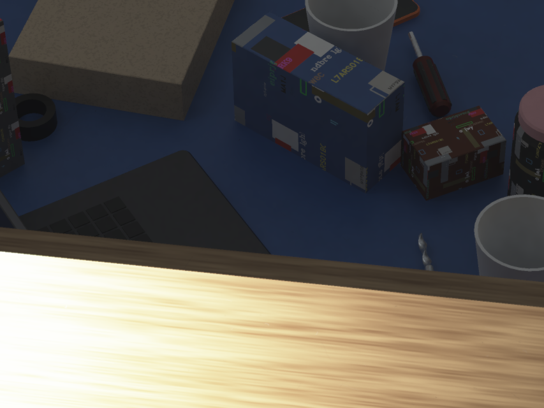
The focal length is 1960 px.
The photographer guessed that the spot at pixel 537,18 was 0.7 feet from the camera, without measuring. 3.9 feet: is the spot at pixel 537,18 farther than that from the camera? yes
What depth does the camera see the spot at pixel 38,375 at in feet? 4.1
